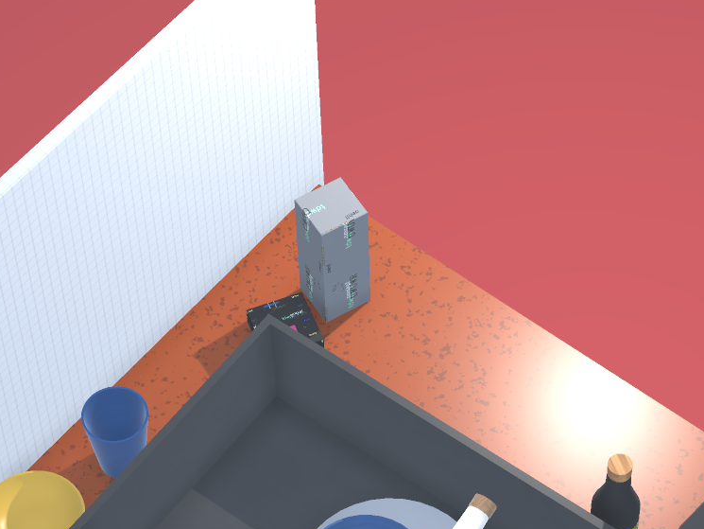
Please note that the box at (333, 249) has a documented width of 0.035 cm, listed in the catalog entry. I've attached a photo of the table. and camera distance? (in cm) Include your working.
0.035 cm can't be right, so I'll go by the picture.
Real span ≈ 9.7 cm
Edges: (297, 252), (368, 247)
Span in pixels = √((368 - 297)² + (252 - 247)²) = 71 px
Focal length ≈ 2810 px
Depth = focal length × real span / span in pixels = 2810 × 9.7 / 71 = 383.9 cm
